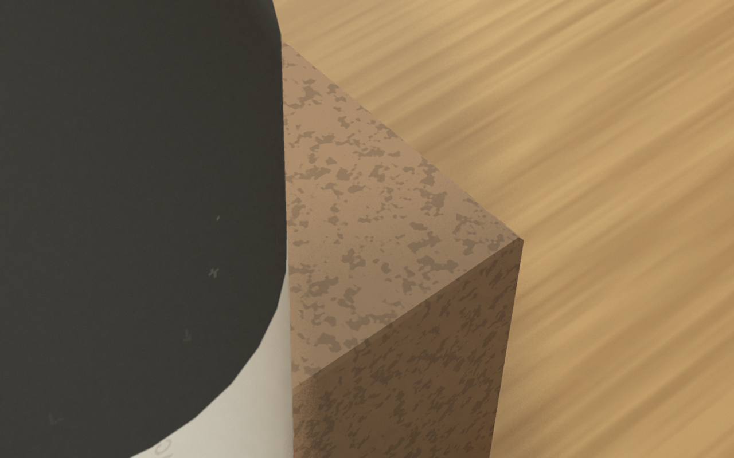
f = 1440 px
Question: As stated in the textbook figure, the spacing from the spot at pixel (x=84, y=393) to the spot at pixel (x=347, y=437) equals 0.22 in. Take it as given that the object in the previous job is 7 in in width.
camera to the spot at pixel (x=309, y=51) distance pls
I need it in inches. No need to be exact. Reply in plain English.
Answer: Roughly 18 in.

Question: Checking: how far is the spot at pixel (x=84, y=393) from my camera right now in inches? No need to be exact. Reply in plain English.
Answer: Its depth is about 6 in.

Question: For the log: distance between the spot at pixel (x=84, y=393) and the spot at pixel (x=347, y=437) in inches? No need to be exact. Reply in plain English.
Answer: About 5 in, going by the photo. Is 0.22 in a typo?

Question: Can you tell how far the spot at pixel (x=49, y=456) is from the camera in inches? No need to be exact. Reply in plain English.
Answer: Maybe 7 in.

